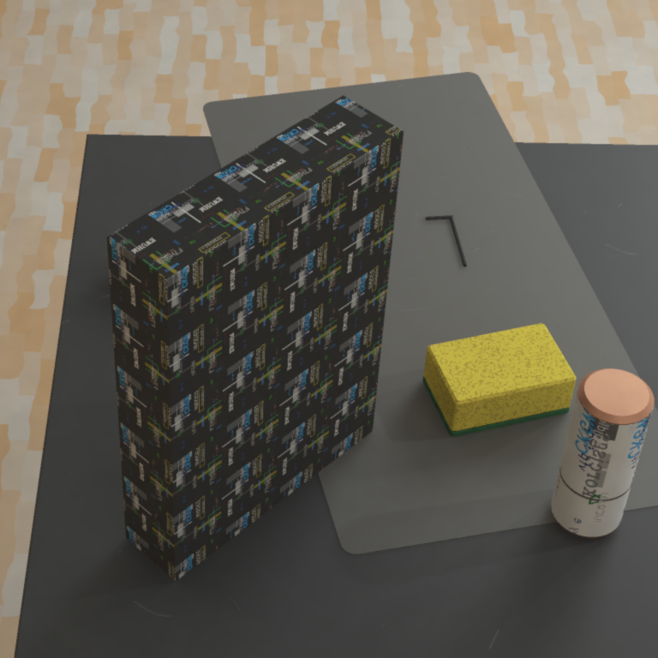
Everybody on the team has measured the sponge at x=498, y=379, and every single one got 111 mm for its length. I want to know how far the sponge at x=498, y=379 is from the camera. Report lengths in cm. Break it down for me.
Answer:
Real size = 11.1 cm (your figure)
Opposite edges: (429, 393), (568, 364)
Size in pixels = √((568 − 429)² + (393 − 364)²) = 142 px
Focal length ≈ 1590 px
Depth = focal length × real size ÷ size in pixels = 1590 × 11.1 ÷ 142 = 124.3 cm
